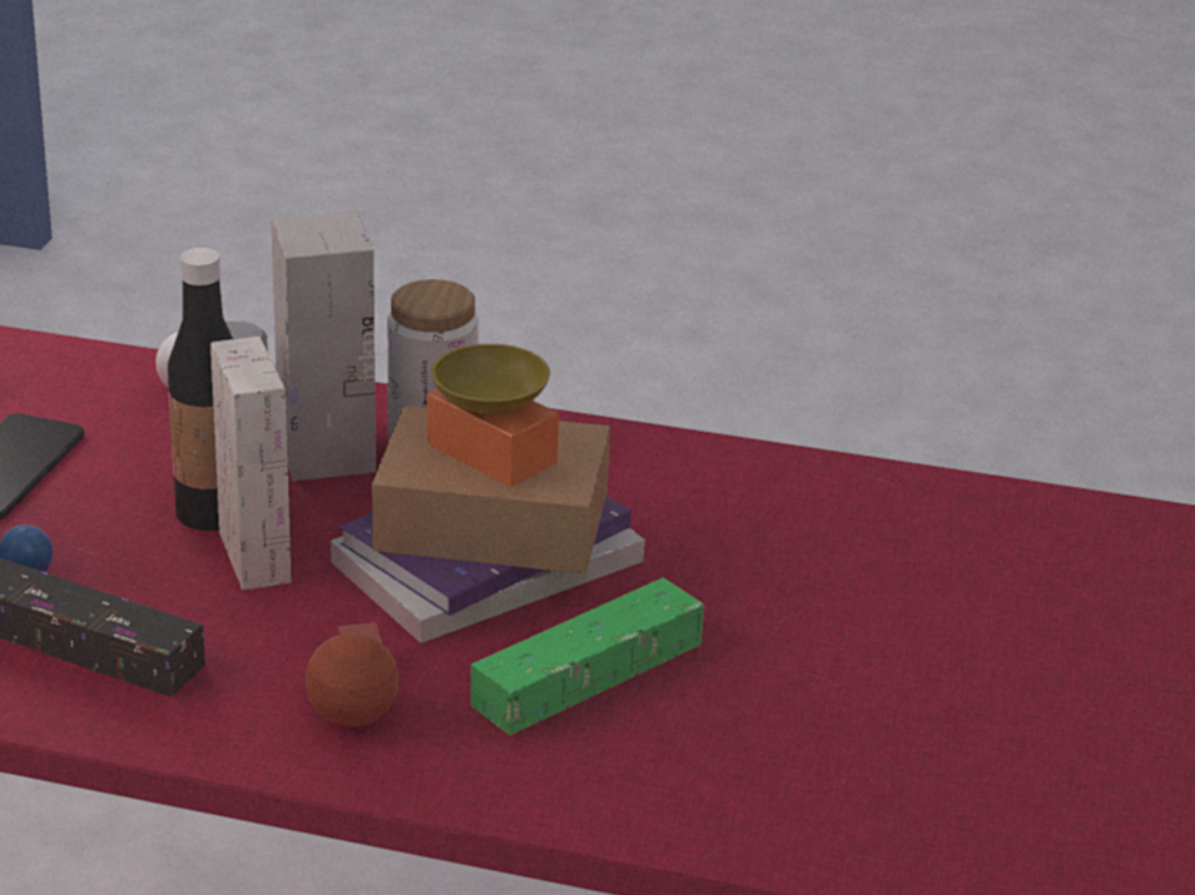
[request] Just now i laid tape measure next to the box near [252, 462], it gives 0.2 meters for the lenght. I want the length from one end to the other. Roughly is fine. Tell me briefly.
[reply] It's 0.2 meters.
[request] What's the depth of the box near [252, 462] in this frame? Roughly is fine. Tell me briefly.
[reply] Depth: 2 meters.
